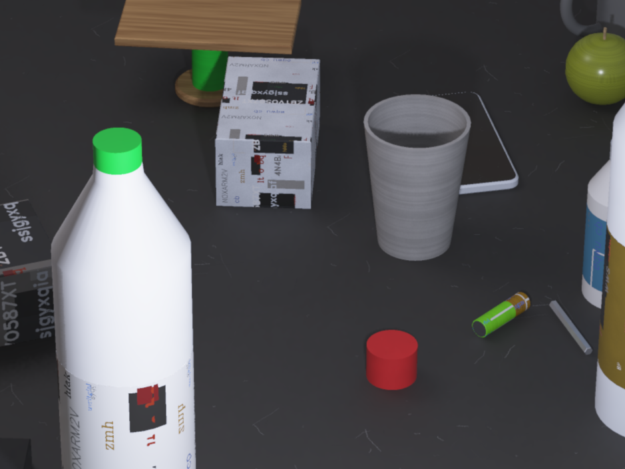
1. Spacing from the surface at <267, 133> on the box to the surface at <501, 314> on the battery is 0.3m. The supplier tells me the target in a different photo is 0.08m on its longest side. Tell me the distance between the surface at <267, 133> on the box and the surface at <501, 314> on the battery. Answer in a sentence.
It comes to 0.3m.
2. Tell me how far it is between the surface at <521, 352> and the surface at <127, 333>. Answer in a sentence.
It comes to 0.5m.
